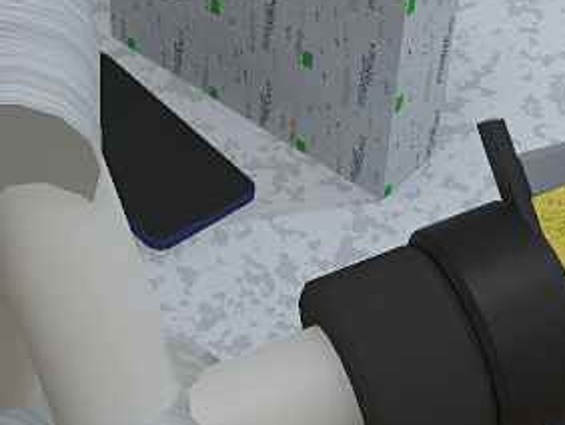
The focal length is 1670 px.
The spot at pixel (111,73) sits 1029 mm from the camera.
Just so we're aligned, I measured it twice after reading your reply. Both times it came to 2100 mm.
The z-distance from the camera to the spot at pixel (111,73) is 2100 mm.
